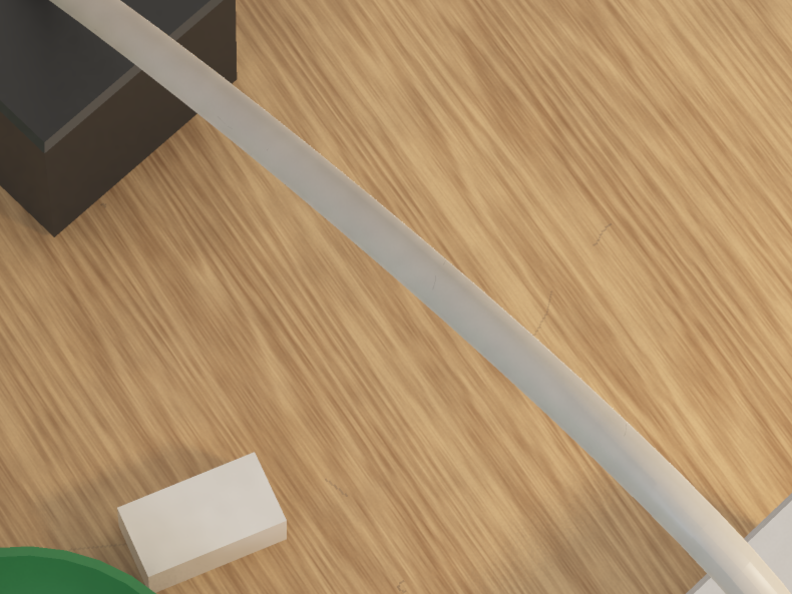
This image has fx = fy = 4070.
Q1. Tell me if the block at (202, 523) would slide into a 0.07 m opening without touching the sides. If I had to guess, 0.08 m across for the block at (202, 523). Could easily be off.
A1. Yes

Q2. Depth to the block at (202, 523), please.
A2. 1.24 m

